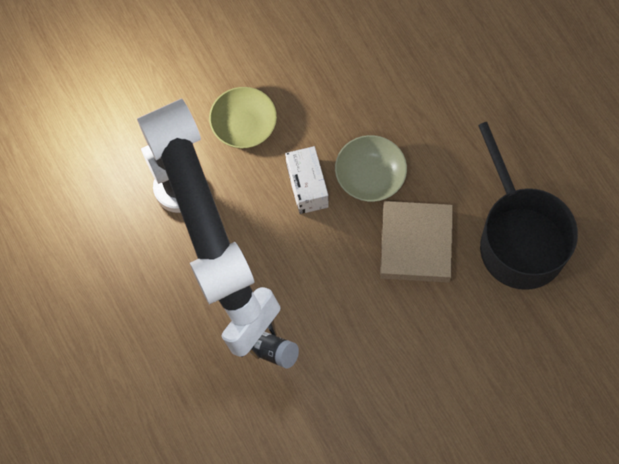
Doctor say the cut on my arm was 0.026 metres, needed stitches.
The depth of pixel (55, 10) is 2.9 metres.
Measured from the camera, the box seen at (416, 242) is 2.6 metres away.
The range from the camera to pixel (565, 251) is 2.6 metres.
